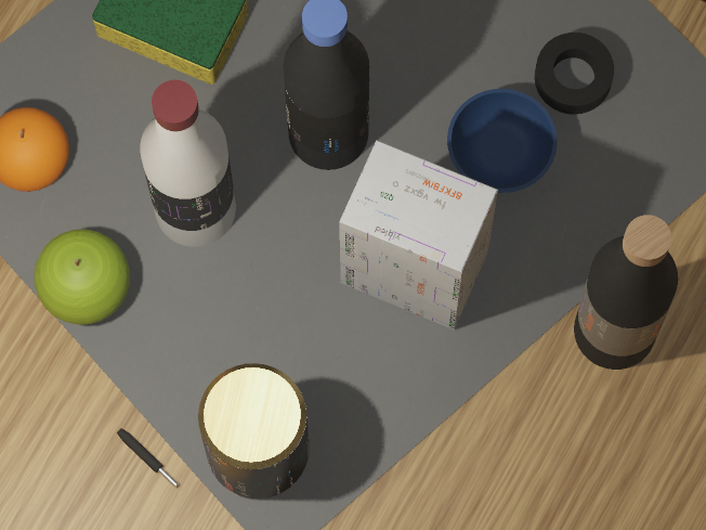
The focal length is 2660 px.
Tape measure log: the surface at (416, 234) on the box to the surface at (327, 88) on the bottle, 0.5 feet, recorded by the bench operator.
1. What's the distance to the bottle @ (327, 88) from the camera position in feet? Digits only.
7.6
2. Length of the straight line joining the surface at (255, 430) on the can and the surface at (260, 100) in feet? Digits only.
1.2
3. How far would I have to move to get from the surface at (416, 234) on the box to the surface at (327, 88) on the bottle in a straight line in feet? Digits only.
0.5
